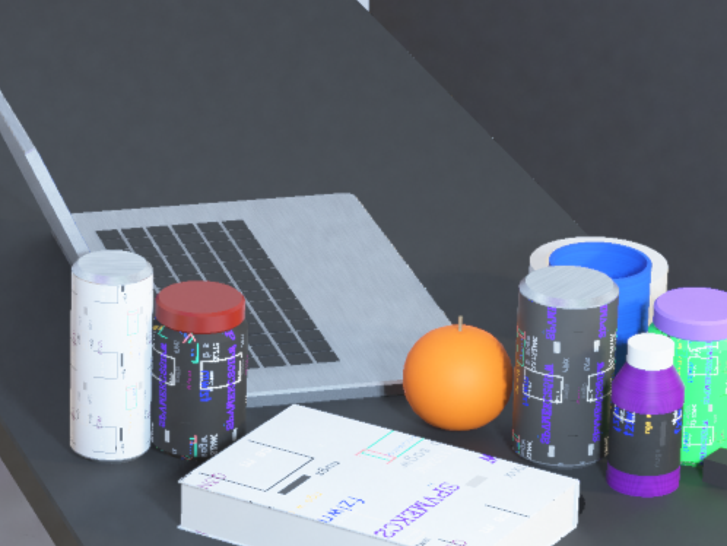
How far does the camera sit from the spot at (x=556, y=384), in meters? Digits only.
3.2

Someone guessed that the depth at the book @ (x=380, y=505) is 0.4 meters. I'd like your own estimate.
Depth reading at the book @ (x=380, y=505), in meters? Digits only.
3.1

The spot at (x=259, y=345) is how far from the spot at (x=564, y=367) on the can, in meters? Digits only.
0.3

